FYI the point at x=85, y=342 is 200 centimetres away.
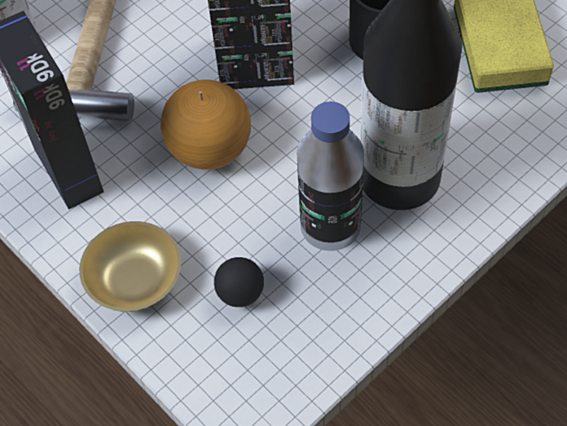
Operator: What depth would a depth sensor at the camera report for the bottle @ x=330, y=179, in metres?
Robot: 0.985 meters
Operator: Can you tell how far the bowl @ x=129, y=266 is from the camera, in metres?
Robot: 1.096 meters
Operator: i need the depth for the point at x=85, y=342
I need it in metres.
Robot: 2 meters
